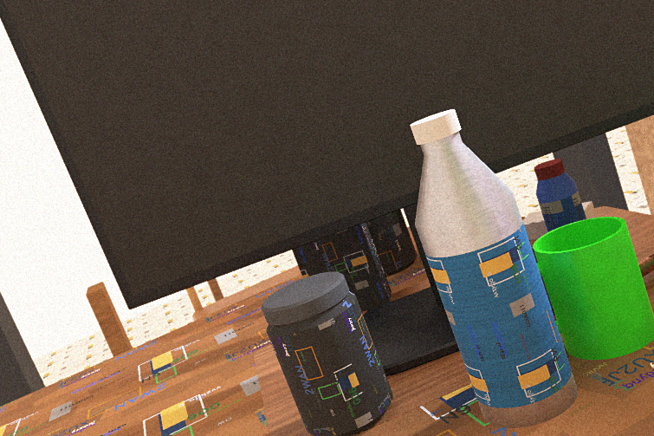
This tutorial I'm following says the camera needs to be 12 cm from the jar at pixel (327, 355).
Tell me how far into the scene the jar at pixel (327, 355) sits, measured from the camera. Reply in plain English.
It's 53.1 cm away.

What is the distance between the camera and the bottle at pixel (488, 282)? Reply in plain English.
The depth is 45.1 cm.

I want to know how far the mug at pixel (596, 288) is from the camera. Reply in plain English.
It's 50.2 cm away.

